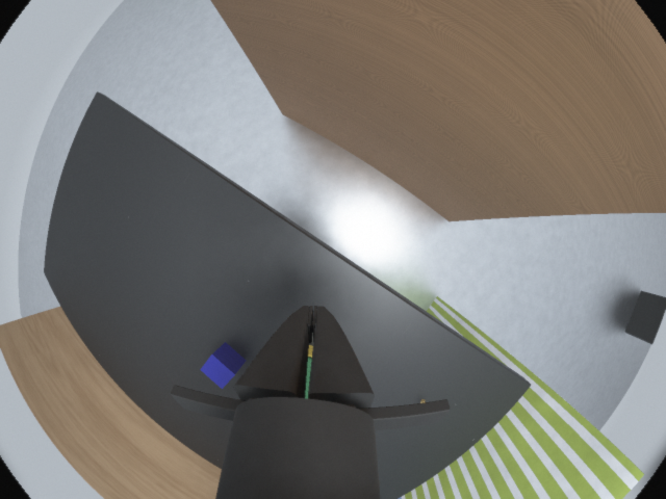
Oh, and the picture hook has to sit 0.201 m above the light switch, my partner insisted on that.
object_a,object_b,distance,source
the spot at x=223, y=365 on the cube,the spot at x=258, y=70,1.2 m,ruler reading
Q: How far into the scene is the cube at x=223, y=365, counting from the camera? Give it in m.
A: 0.31
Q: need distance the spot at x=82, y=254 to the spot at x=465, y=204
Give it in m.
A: 1.406
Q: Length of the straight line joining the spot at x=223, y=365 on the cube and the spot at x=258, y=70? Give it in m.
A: 1.2
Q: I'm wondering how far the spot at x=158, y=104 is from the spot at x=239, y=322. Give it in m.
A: 2.298
